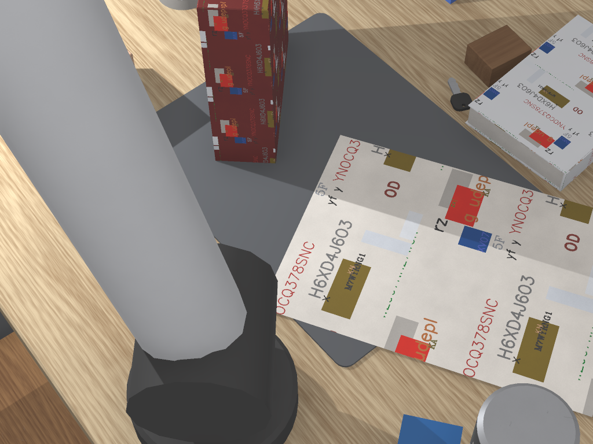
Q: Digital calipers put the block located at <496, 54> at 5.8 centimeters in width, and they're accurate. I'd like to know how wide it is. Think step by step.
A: True size = 5.8 cm (given)
There's nothing to calculate: the width is 5.8 cm.
